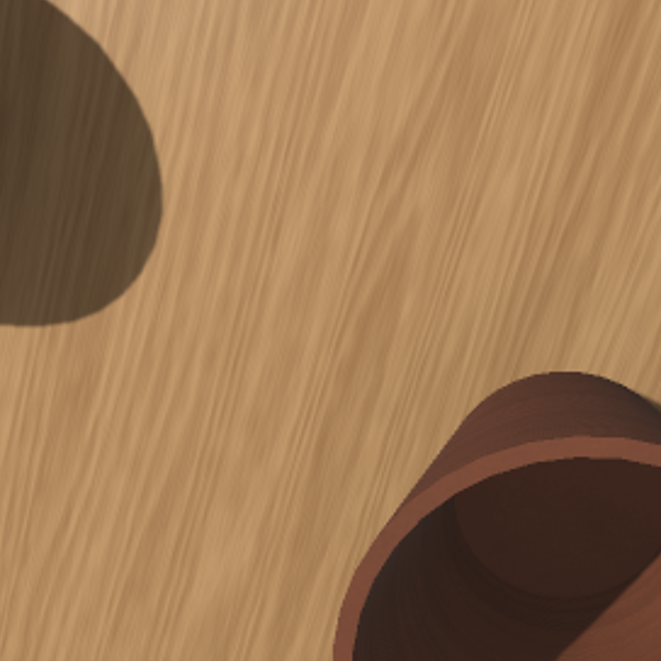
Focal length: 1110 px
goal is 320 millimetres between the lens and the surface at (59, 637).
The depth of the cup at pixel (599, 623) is 223 millimetres.
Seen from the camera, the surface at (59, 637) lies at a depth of 261 millimetres.
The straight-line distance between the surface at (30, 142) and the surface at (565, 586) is 146 millimetres.
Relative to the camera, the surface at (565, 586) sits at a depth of 234 millimetres.
